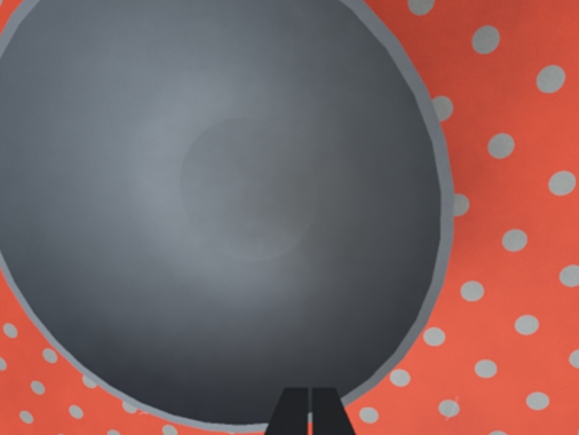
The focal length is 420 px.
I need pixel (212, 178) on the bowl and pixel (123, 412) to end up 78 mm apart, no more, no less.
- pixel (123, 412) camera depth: 211 mm.
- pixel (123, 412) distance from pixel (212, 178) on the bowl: 136 mm.
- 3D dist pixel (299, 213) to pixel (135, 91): 71 mm.
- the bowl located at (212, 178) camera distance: 164 mm.
